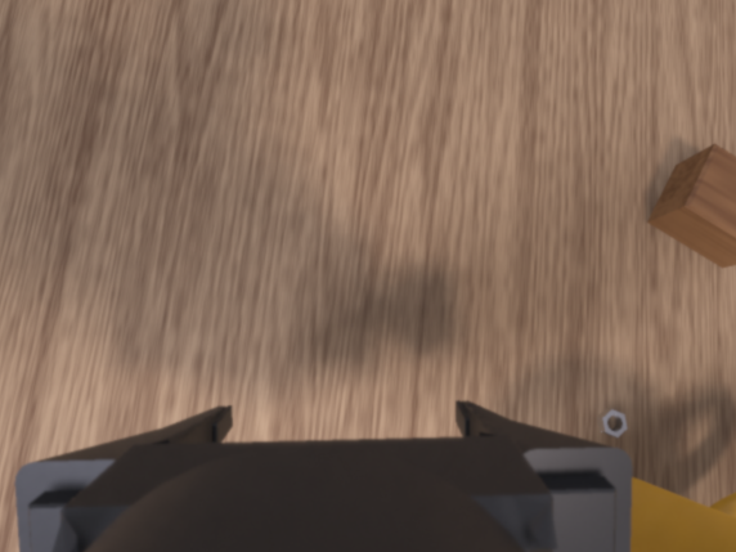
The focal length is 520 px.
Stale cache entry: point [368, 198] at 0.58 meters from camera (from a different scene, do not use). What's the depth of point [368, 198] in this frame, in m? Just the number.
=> 0.22
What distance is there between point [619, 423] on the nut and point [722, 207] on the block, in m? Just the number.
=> 0.1
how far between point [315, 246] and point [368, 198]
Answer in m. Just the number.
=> 0.03
